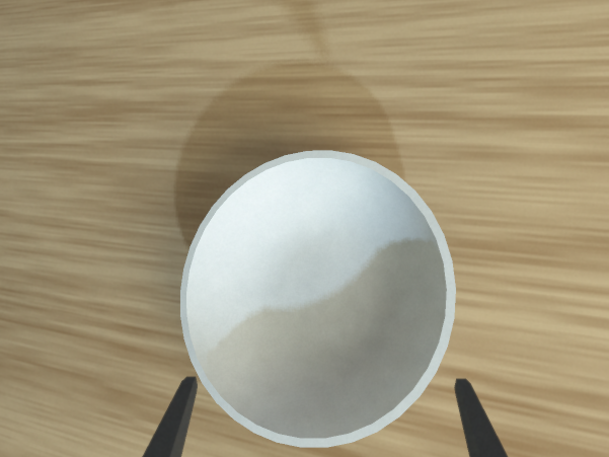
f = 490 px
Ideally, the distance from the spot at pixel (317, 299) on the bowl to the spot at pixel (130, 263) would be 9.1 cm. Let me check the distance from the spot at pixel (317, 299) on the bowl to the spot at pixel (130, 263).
10.3 cm

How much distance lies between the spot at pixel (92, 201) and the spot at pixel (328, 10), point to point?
15.5 cm

